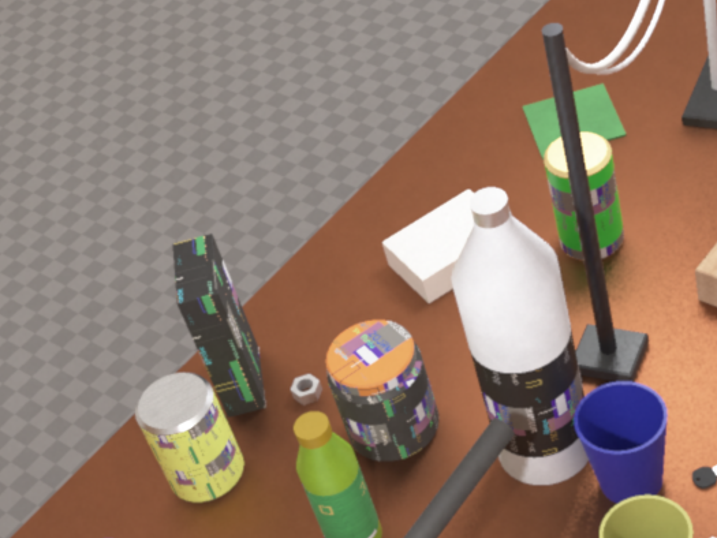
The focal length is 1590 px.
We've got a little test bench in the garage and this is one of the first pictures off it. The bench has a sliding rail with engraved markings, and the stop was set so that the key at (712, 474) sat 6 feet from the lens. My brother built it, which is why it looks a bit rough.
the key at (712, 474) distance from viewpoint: 6 feet
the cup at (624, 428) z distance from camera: 6 feet
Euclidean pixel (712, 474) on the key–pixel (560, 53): 2 feet
